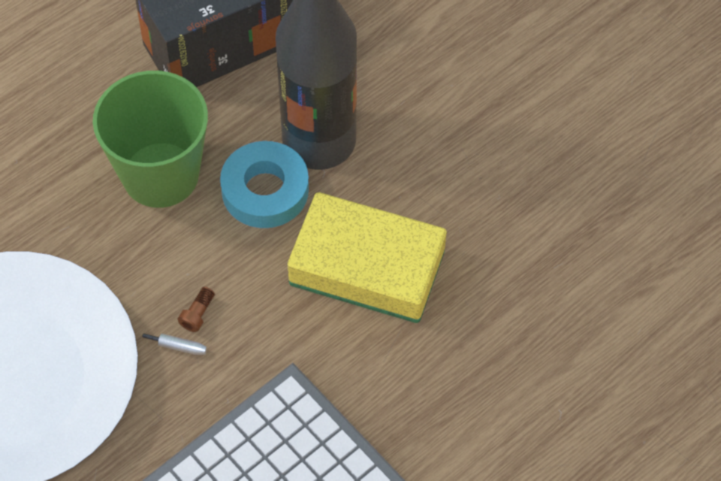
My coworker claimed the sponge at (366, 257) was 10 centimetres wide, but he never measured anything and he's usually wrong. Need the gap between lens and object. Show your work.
Real size ≈ 7.5 cm
Edge pixels: (352, 304), (380, 209)
Apparent size = √((380 − 352)² + (304 − 209)²) = 99 px
Focal length ≈ 1730 px
Distance = focal length × real size / apparent size = 1730 × 7.5 / 99 = 131.1 cm
